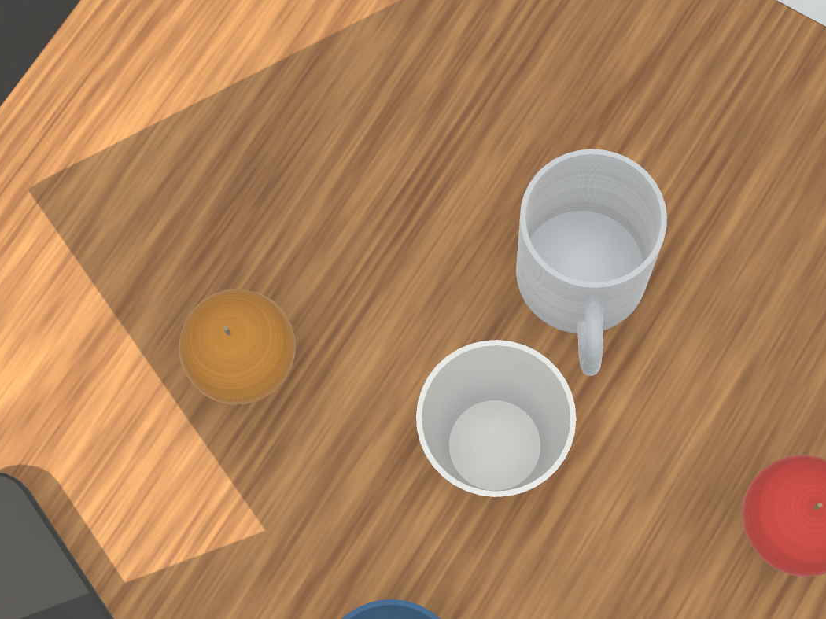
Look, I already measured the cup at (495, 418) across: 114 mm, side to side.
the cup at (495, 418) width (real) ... 114 mm
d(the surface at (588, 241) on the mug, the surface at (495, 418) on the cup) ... 165 mm
